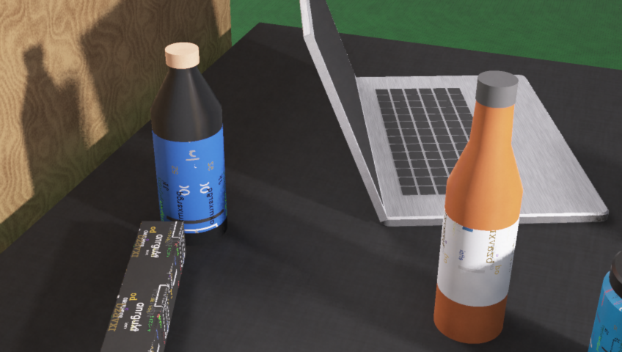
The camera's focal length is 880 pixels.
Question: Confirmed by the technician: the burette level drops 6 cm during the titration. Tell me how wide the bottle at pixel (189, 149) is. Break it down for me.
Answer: Distance from the camera: about 83.2 cm
Edges: (154, 146), (223, 141)
Span in the image = sqrt((223 - 154)^2 + (146 - 141)^2) = 69 px
Actual span = distance from the camera * span in the image / focal length = 83.2 * 69 / 880 = 6.5 cm
